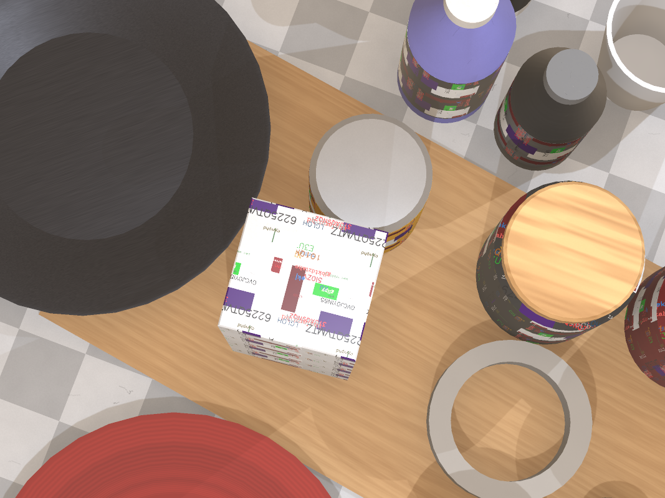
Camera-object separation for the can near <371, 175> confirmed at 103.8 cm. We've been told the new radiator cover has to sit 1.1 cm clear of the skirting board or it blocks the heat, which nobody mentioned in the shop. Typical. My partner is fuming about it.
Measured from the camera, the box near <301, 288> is 94.1 cm away.
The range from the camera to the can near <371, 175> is 103.8 cm.
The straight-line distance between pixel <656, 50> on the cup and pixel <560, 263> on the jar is 22.5 cm.
